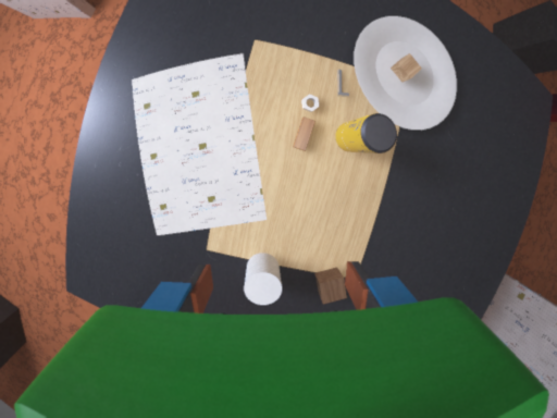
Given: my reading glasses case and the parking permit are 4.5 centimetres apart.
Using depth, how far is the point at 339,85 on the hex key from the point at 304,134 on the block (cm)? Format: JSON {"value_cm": 11.1}
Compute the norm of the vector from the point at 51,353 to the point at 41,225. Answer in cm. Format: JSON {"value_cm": 119.6}
